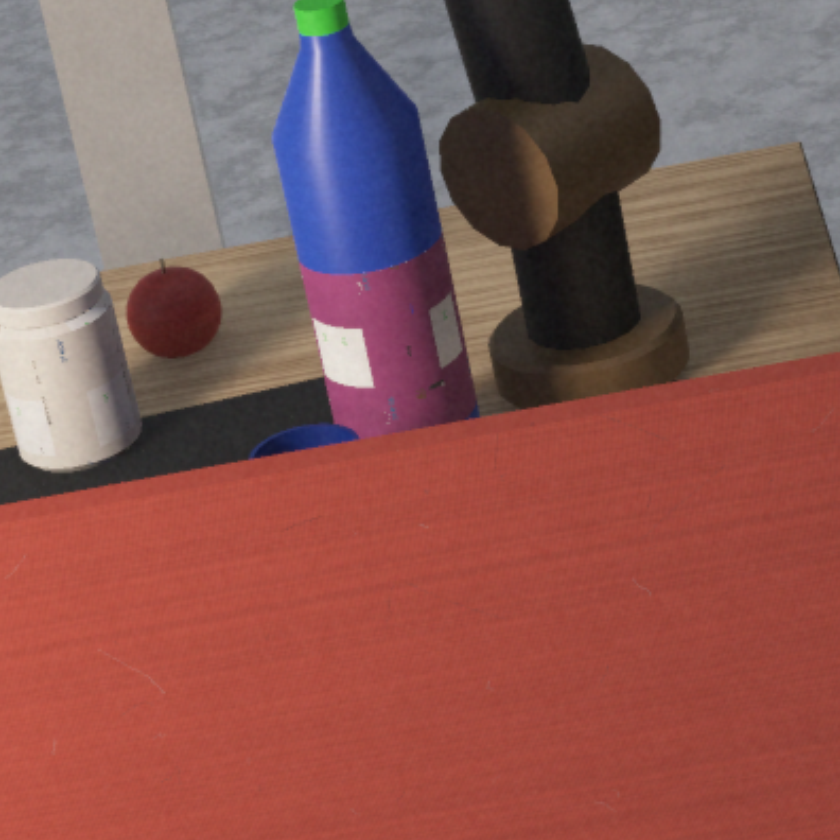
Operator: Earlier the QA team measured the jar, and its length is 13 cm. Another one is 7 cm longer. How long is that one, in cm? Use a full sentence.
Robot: That comes to 20 cm.
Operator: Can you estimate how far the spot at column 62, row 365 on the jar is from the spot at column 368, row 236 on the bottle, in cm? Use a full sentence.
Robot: The Euclidean distance from the spot at column 368, row 236 on the bottle to the spot at column 62, row 365 on the jar measures 26 cm.
